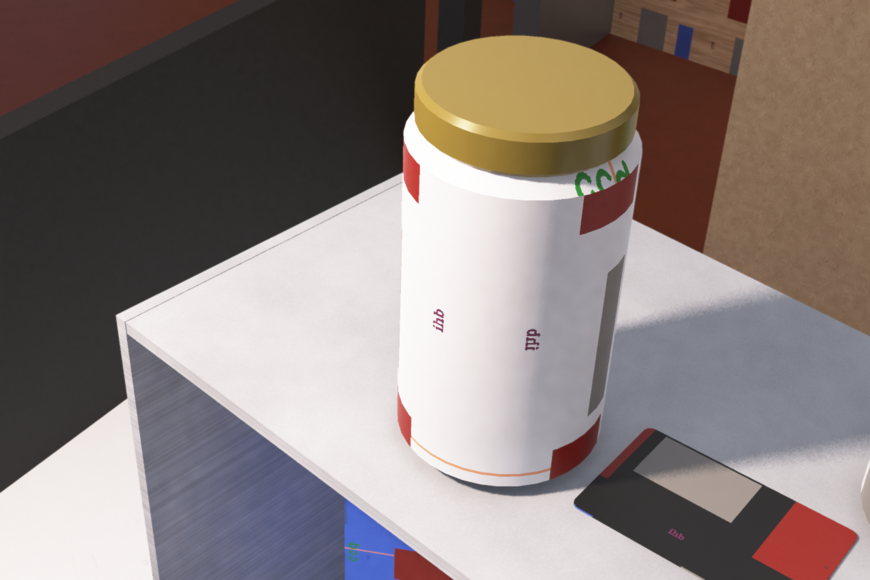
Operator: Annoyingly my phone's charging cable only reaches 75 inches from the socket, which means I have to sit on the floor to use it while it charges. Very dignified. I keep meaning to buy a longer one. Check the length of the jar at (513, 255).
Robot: Maybe 6 inches.
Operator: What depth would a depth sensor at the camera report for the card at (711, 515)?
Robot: That's 18 inches.
